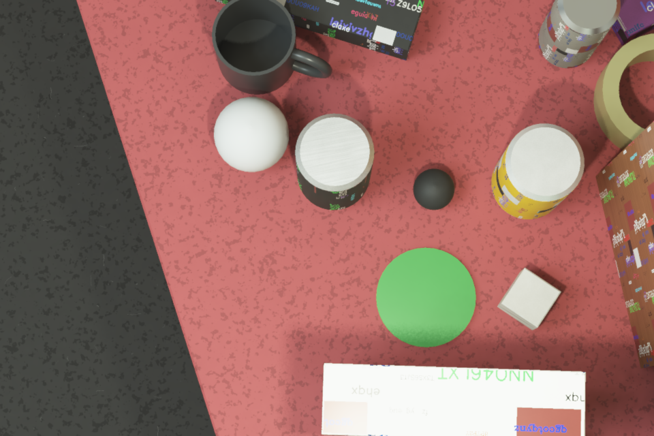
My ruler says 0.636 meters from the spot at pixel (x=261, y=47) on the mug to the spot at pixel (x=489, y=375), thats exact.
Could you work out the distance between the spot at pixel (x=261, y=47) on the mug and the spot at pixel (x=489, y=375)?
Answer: 0.636 meters.
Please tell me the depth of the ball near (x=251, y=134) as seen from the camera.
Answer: About 1.987 meters.
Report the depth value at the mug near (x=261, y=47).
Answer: About 2.09 meters.
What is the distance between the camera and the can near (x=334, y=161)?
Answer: About 1.903 meters.
